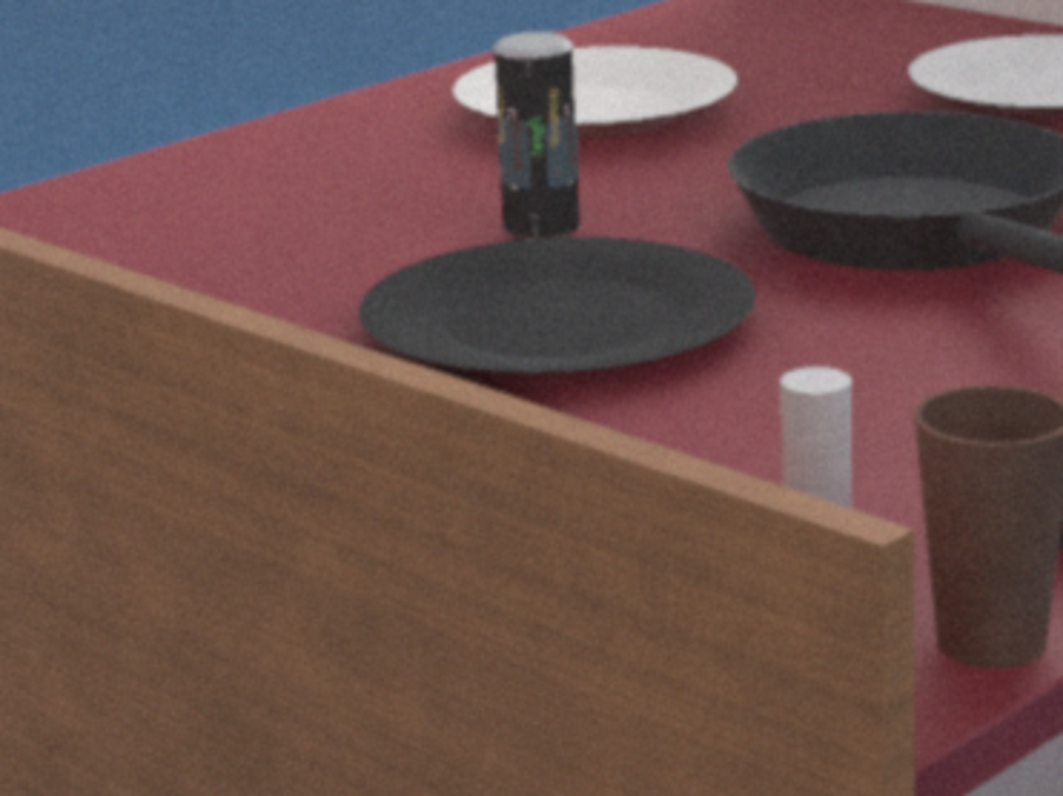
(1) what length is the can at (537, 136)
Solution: 0.14 meters
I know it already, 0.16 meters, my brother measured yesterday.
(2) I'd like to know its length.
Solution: 0.16 meters
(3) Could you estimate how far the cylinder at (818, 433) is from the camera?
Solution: 1.62 meters
